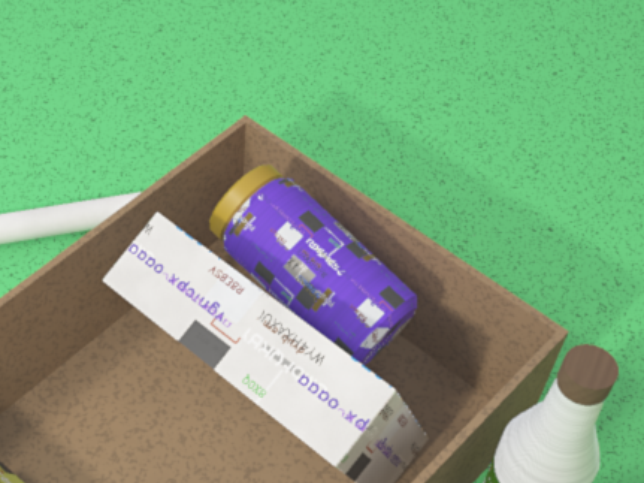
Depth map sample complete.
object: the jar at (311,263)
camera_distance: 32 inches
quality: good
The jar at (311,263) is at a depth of 32 inches.
